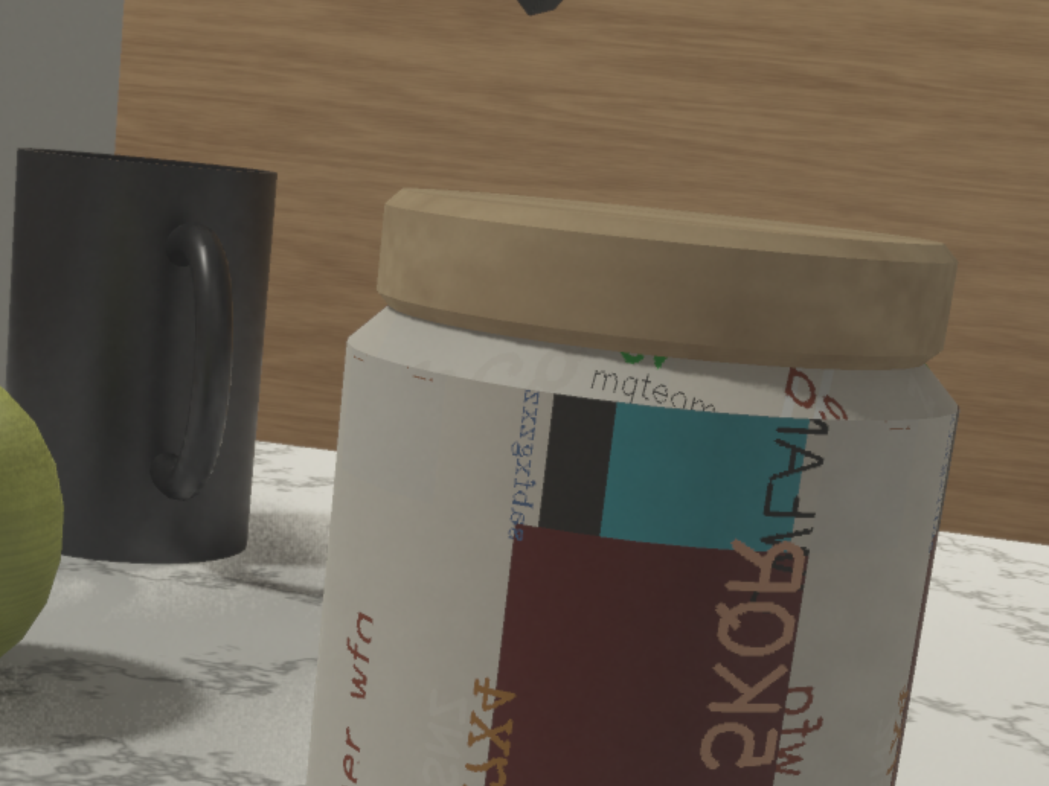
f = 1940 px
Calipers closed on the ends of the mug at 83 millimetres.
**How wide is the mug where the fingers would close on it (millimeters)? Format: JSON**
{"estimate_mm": 54}

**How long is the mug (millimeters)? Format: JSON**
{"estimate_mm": 83}

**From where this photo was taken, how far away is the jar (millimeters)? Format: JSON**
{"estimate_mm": 169}

